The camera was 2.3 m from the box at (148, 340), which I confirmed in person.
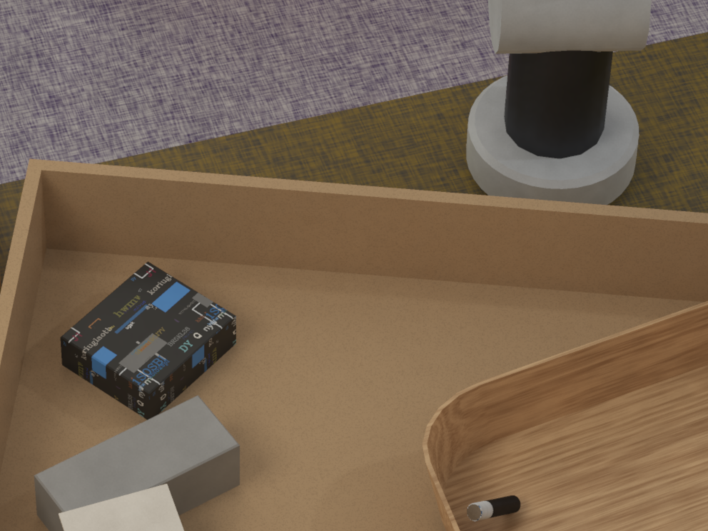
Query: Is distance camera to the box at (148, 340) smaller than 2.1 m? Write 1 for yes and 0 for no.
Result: 0
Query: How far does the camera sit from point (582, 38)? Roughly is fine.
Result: The camera is 2.3 m from point (582, 38).
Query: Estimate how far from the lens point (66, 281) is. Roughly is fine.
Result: 2.4 m from the camera.
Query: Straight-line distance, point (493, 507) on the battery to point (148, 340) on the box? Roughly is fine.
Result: I get 0.3 m.
